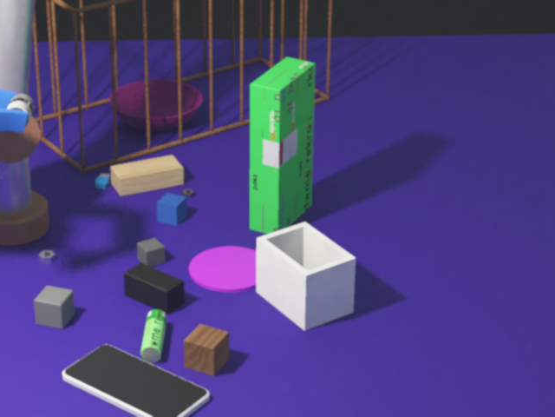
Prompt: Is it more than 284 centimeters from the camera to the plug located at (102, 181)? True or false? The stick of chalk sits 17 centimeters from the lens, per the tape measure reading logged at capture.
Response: false

